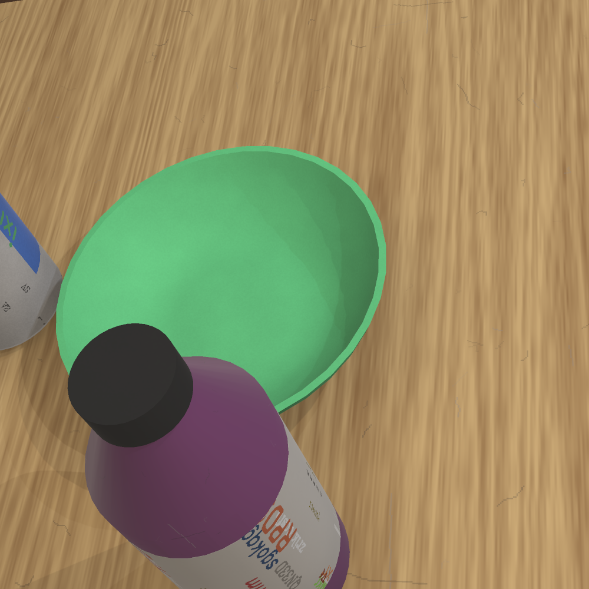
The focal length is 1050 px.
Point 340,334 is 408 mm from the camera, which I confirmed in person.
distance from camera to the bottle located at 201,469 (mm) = 278
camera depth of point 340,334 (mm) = 408
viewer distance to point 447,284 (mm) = 422
